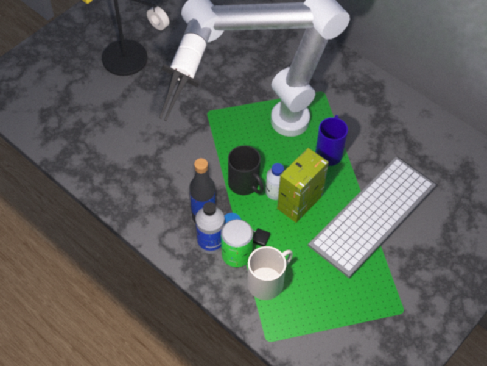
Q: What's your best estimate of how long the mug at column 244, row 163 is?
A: 0.4 ft.
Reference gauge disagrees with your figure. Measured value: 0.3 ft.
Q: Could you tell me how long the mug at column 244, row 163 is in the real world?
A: 0.3 ft.
